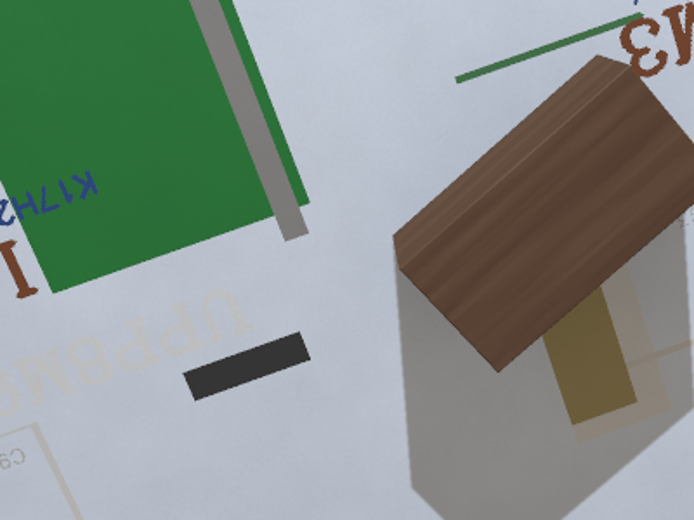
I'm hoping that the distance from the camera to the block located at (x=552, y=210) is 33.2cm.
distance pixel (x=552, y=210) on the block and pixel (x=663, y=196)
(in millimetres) 27
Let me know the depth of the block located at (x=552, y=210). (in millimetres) 249
